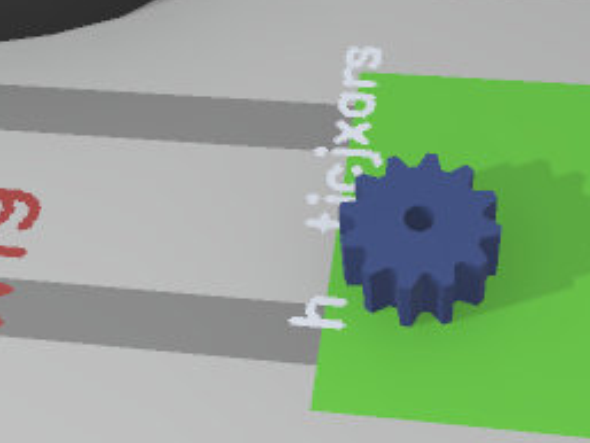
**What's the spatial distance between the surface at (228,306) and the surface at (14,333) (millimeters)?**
41

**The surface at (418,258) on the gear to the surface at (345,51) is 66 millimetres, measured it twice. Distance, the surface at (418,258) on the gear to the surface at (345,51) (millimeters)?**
66

